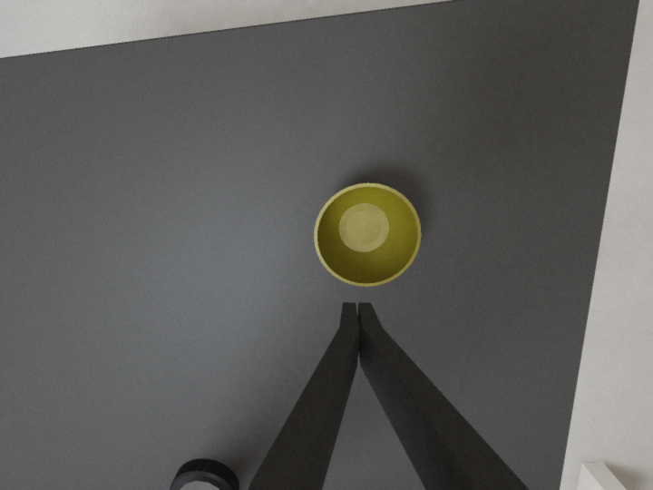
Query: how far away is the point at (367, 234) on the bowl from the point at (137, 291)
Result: roughly 268 millimetres
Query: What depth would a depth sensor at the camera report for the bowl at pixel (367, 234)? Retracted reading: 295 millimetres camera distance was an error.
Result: roughly 308 millimetres
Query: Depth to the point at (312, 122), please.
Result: roughly 284 millimetres
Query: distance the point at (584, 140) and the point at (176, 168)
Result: roughly 393 millimetres
